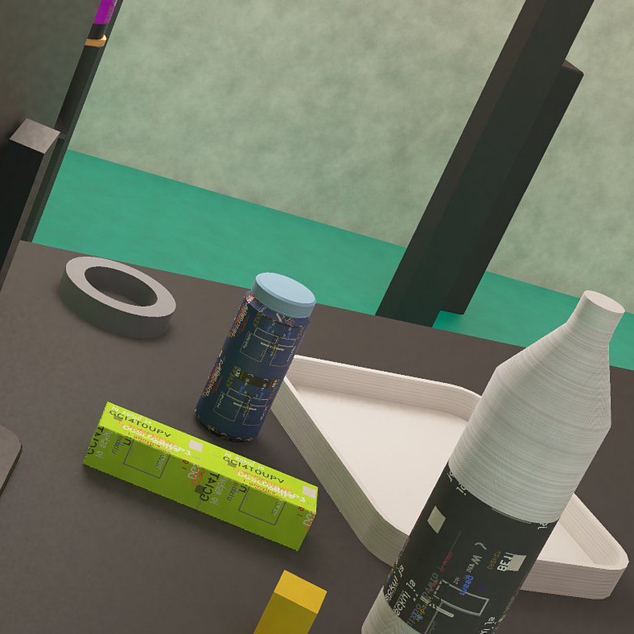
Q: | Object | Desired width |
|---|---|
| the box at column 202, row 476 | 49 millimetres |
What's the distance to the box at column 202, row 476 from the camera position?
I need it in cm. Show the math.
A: Physical size ≈ 5.5 cm
Edge pixels: (191, 507), (216, 446)
Size in pixels = sqrt((216 - 191)^2 + (507 - 446)^2) = 66 px
Focal length ≈ 1690 px
Depth = focal length * physical size / size in pixels = 1690 * 5.5 / 66 = 140.8 cm
